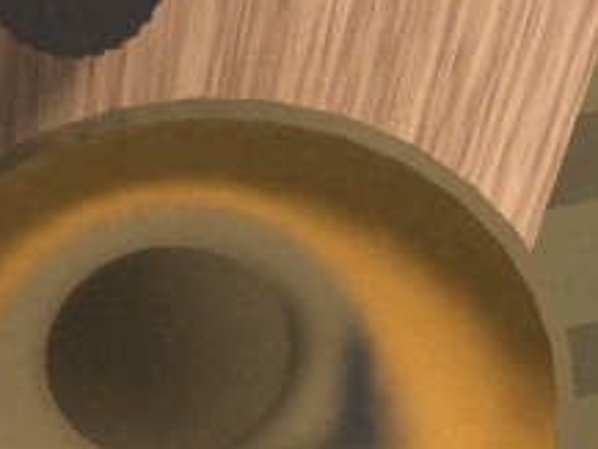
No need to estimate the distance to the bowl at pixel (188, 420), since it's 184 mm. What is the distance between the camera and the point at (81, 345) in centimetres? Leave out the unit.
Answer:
17.3
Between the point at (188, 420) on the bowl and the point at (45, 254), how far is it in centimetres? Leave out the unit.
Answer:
4.5
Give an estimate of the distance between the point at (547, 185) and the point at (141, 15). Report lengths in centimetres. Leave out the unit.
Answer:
8.6
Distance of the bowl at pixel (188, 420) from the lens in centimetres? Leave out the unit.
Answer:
18.4
